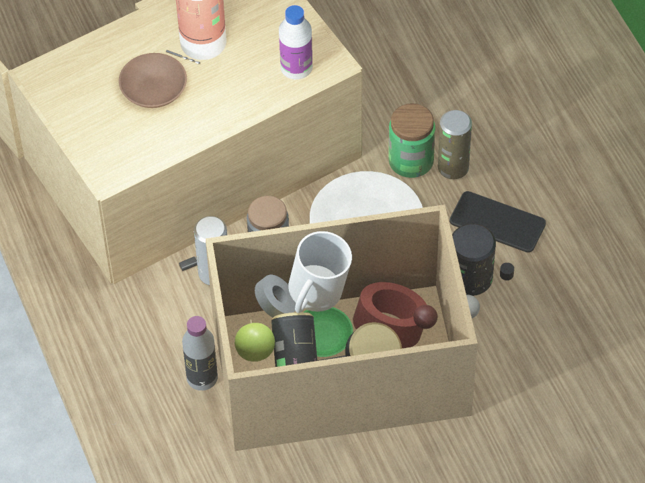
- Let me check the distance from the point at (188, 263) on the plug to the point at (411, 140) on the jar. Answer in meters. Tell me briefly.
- Close to 0.42 metres.
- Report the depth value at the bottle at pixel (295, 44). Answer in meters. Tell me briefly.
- It's roughly 3.7 metres from the lens.
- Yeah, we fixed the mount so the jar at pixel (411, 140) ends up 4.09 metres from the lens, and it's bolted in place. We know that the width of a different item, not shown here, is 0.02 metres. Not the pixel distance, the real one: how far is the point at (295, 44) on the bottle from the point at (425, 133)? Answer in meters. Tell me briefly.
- It comes to 0.32 metres.
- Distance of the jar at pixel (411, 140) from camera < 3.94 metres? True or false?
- False.
